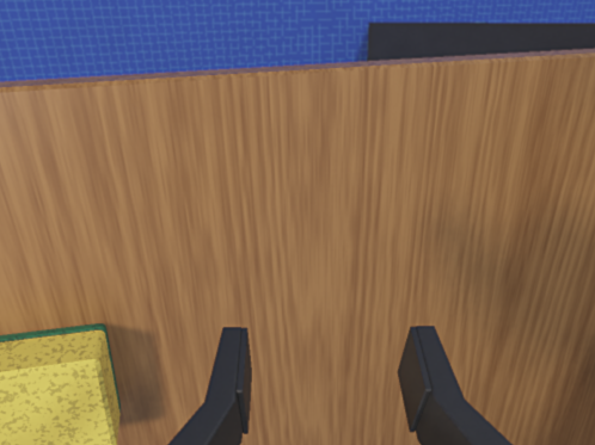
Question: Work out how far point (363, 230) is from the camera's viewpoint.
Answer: The depth is 28 centimetres.

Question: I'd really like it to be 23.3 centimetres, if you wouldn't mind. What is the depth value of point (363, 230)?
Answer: I'd say 28 centimetres.

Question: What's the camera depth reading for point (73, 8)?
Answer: Around 79.4 centimetres.

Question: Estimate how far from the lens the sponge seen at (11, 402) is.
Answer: It's 22.2 centimetres away.

